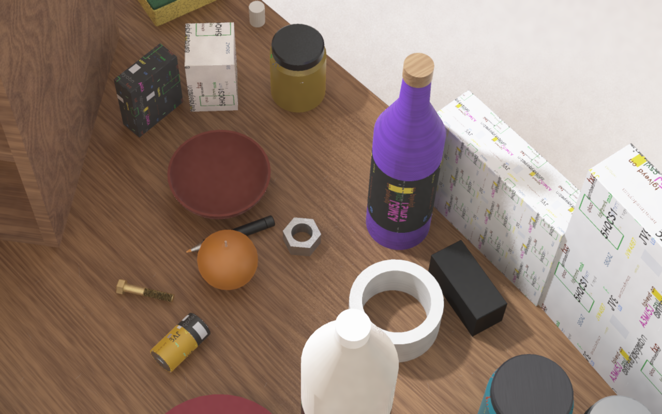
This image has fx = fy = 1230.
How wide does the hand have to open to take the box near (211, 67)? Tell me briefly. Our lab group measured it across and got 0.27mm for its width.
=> I think there's been a mix-up: it looks like 60mm, not 0.27mm.
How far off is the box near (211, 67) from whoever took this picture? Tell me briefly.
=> Close to 1452mm.
